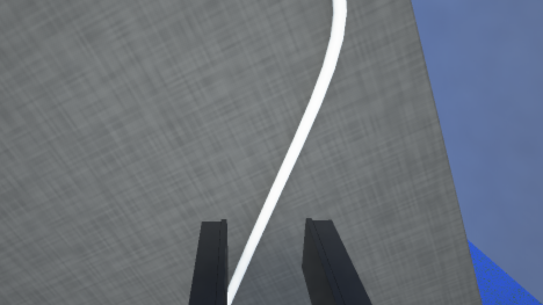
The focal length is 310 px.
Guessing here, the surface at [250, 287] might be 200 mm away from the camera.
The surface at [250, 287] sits 216 mm from the camera.
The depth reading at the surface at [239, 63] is 158 mm.
